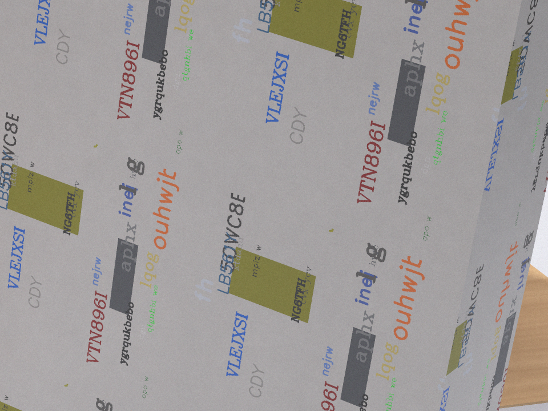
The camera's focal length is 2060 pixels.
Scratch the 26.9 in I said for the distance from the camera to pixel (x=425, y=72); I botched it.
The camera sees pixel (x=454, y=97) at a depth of 22.8 in.
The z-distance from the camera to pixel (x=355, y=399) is 24.5 in.
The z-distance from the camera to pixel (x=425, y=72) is 22.9 in.
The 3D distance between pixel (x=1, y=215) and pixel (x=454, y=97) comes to 6.8 in.
